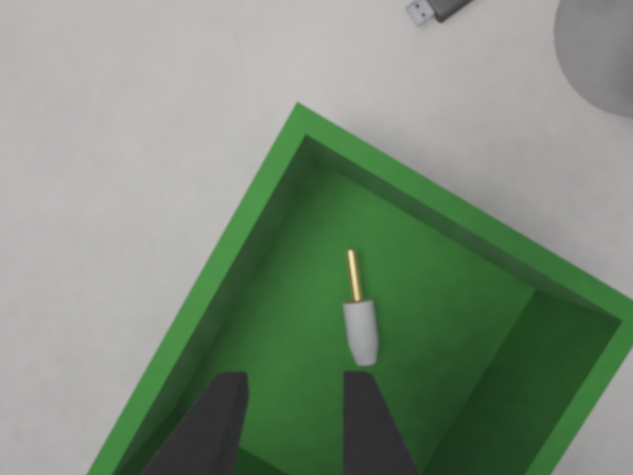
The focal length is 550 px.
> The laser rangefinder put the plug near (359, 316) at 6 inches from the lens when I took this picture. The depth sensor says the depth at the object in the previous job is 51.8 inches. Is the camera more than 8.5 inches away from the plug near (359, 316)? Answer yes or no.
no
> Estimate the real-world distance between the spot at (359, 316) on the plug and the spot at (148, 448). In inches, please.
about 2.6 inches
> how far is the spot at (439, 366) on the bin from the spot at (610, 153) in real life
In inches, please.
about 3.1 inches
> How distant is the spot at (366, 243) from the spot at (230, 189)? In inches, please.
about 1.7 inches
